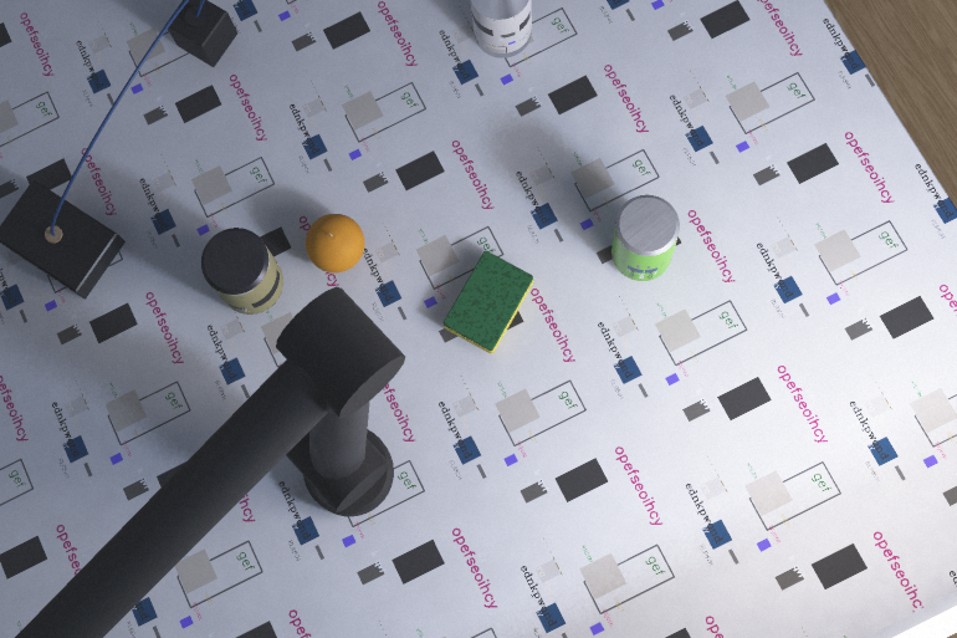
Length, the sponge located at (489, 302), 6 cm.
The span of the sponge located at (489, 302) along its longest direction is 6 cm.
